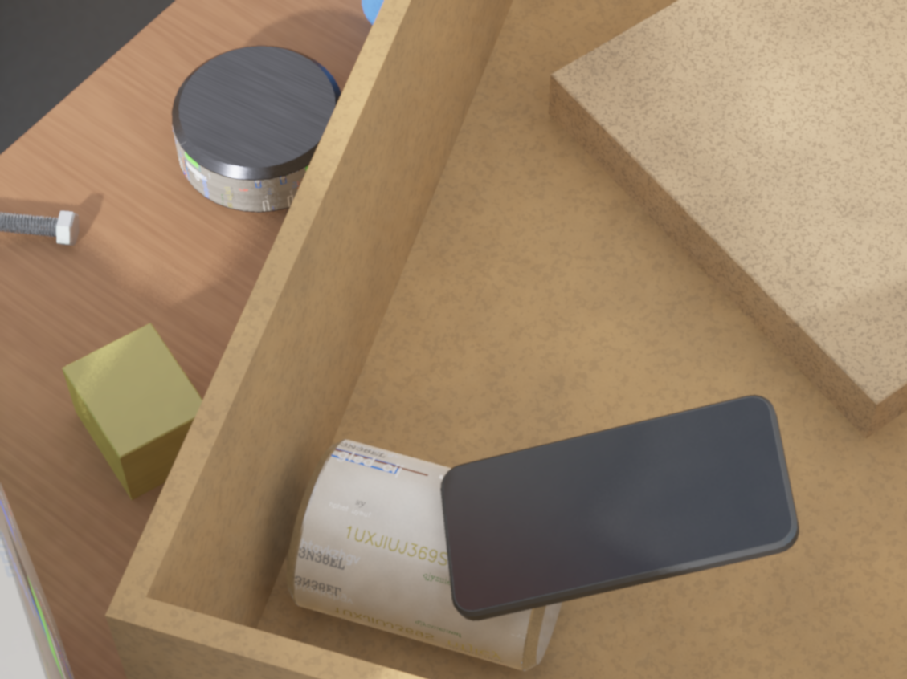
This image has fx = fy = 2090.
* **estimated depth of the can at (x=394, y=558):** 0.86 metres
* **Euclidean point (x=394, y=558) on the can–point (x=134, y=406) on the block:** 0.15 metres
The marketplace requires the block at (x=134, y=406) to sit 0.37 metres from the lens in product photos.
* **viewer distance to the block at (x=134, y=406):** 0.93 metres
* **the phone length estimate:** 0.14 metres
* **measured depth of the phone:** 0.83 metres
